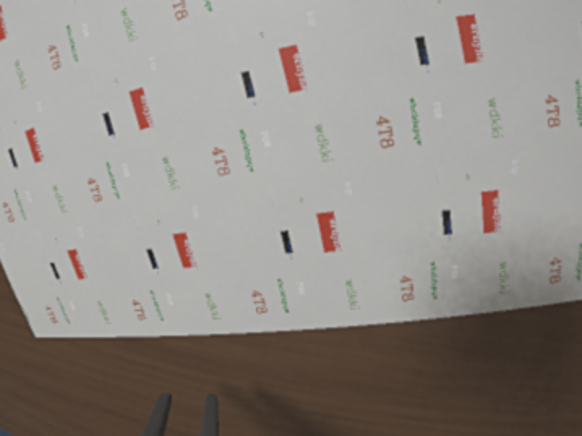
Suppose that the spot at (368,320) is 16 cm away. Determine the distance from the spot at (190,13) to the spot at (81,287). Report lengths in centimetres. 12.6
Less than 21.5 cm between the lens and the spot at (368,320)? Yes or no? Yes.
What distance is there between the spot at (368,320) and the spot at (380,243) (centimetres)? 3.1
